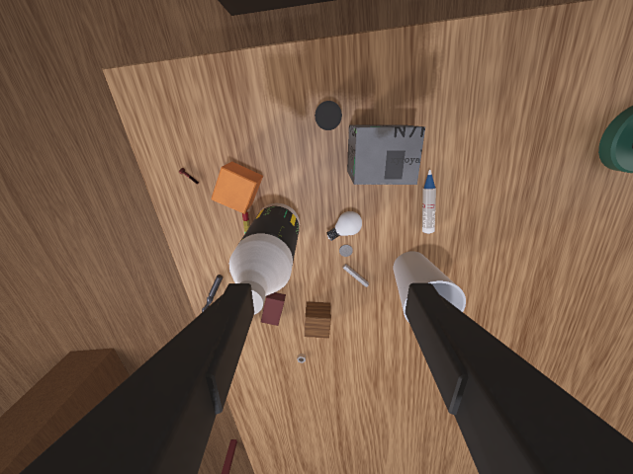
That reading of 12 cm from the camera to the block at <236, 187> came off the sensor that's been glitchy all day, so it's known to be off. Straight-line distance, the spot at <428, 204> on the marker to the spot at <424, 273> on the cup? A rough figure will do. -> Around 10 cm
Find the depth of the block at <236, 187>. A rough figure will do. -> Around 35 cm
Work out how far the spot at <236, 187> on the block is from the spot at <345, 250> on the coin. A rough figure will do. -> Around 20 cm
